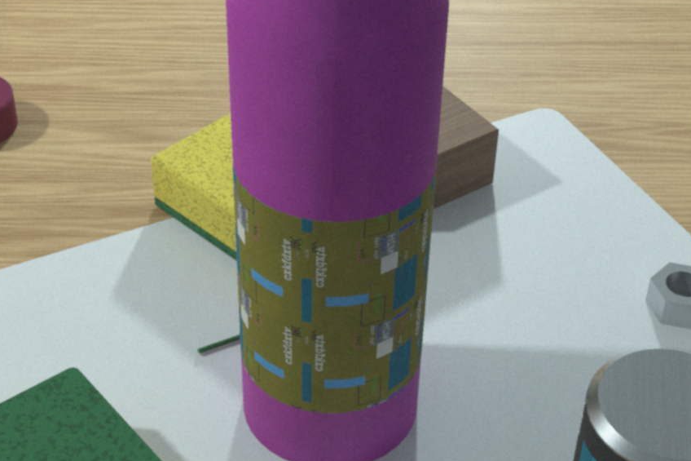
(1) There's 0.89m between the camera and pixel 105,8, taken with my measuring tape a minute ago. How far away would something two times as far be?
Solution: It works out to 1.78m.
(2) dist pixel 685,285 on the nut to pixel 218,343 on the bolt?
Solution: The straight-line distance between pixel 685,285 on the nut and pixel 218,343 on the bolt is 0.237m.
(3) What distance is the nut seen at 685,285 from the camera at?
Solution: The distance between the lens and the nut seen at 685,285 is 0.684m.
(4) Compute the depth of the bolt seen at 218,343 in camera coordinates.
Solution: The bolt seen at 218,343 sits 0.651m from the camera.
